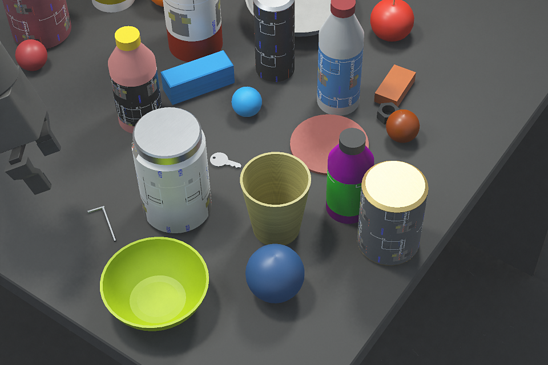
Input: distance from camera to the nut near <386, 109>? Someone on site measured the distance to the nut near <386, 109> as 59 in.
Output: 59 in
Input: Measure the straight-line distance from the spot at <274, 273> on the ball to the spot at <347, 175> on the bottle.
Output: 6.3 in
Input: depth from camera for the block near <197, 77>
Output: 59 in
